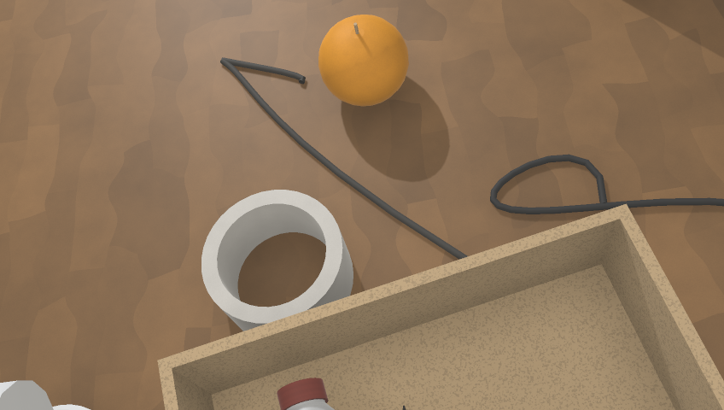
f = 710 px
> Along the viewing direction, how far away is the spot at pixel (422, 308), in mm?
About 464 mm from the camera.
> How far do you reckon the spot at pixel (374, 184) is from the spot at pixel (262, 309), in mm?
approx 141 mm
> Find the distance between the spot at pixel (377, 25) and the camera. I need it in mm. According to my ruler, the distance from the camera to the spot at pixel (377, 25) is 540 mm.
Using the given value, 540 mm.
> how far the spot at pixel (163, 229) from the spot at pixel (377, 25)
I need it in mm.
230 mm
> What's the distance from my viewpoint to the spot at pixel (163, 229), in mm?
The depth is 558 mm.
